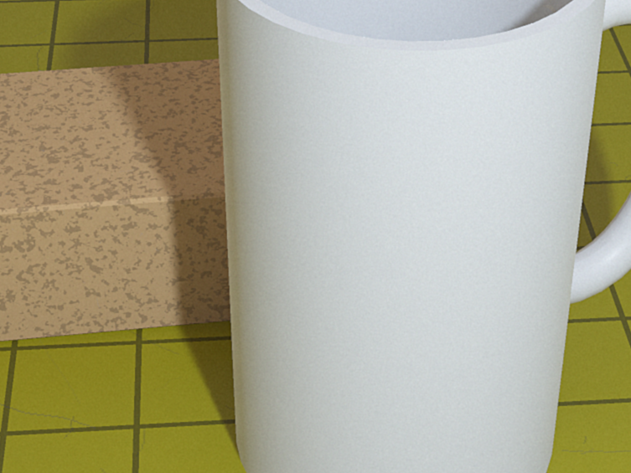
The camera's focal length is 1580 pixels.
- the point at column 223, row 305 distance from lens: 0.365 metres
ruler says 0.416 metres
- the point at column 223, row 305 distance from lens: 0.416 metres
